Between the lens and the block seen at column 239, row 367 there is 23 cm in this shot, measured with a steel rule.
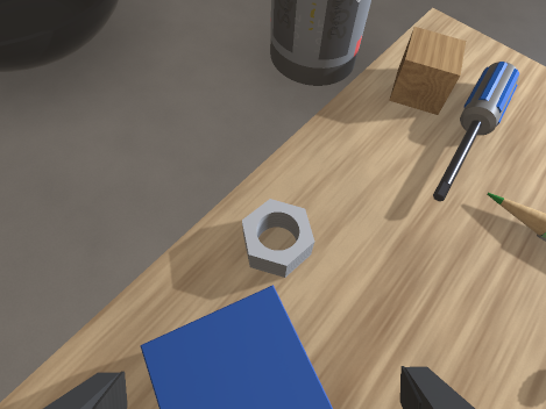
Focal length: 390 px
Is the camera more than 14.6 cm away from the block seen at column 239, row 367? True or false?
true
